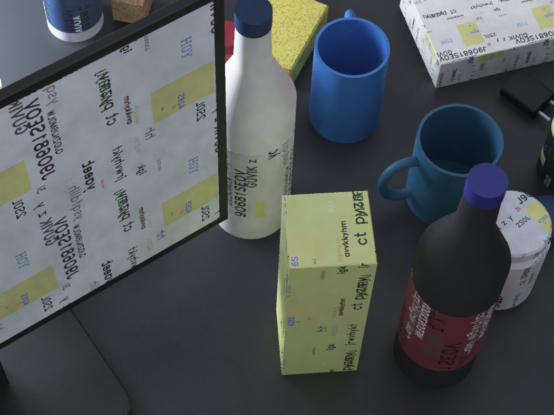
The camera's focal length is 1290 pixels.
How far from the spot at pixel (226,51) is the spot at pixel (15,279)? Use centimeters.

32.6 centimeters

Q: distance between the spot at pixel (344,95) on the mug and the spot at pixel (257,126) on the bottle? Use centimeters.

17.6 centimeters

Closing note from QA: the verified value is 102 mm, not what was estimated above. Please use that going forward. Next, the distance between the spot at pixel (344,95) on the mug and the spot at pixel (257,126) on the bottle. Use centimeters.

10.2 centimeters

